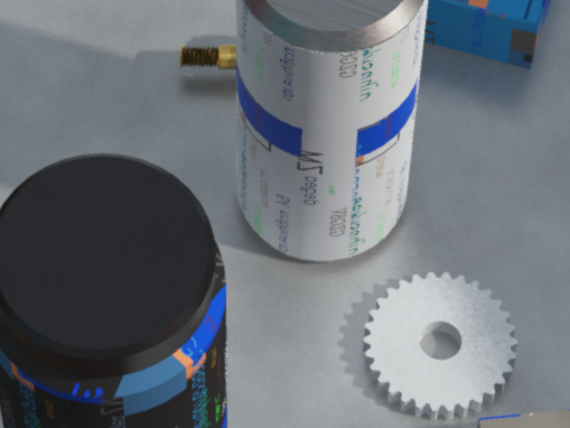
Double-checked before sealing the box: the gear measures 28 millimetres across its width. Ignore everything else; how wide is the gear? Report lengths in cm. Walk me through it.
Actual size = 2.8 cm (as stated)
No estimate is needed, so the answer is 2.8 cm.
